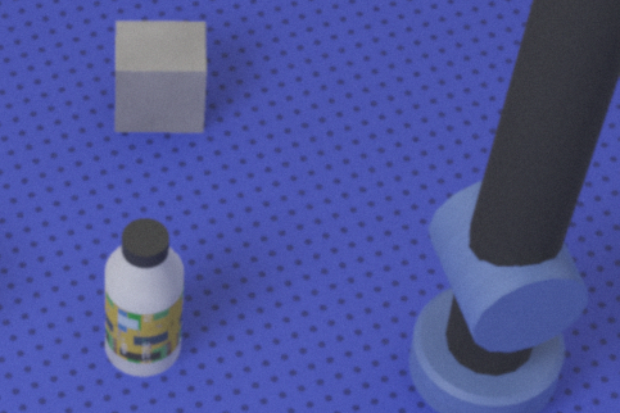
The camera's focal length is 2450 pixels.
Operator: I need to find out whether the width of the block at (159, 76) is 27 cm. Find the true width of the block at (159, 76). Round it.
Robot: ~6 cm
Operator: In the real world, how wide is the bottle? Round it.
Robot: ~5 cm
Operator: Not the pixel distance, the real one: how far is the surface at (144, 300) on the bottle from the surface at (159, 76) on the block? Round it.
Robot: ~21 cm
